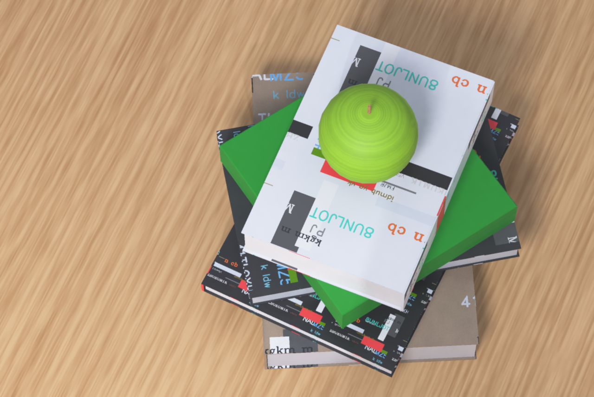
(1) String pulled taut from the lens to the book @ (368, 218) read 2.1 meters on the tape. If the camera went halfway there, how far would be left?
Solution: 1.05 meters
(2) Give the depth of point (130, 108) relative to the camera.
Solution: 2.32 meters
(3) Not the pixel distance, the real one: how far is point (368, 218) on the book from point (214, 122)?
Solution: 0.28 meters
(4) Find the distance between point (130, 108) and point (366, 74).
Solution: 0.28 meters
